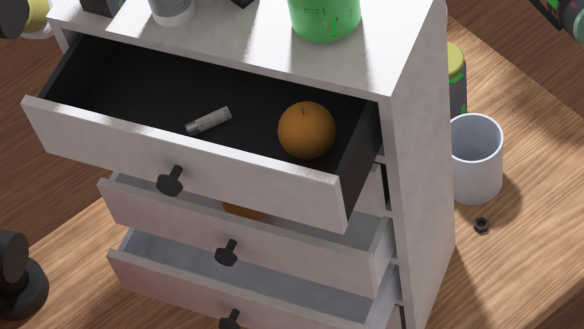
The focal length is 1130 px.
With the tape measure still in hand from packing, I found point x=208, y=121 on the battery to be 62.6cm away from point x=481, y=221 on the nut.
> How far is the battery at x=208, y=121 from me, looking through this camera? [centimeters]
136.4cm.
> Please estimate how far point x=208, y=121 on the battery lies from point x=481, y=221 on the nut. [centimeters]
62.6cm.
